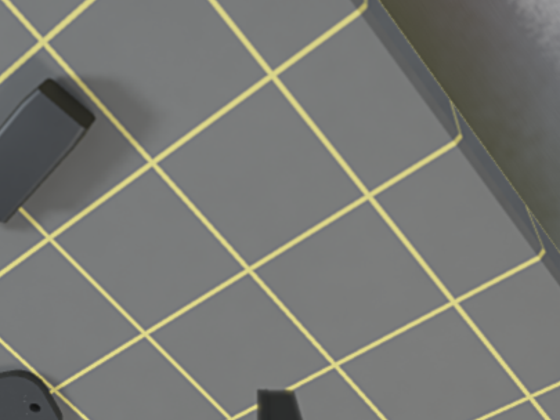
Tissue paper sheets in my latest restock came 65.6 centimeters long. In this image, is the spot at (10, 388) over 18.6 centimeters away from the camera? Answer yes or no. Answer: Yes.
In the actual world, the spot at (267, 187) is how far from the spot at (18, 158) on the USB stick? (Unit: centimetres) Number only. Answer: 6.5
